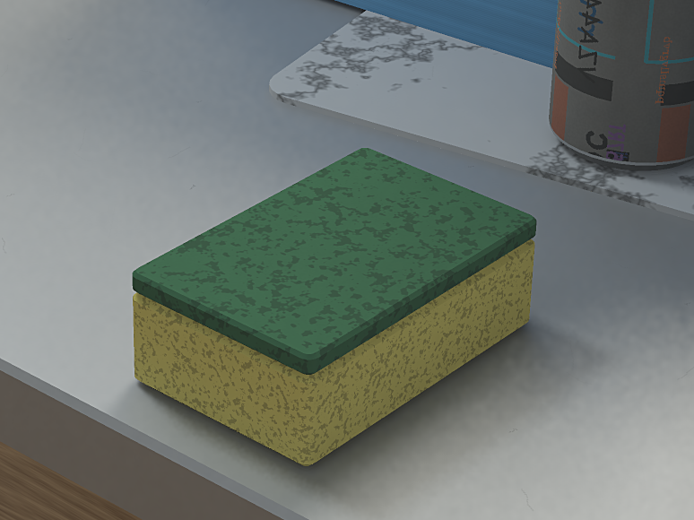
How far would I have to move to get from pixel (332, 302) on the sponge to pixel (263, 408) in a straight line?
3.2 cm
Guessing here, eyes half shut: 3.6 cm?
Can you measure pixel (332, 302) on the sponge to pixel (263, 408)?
3.2 cm
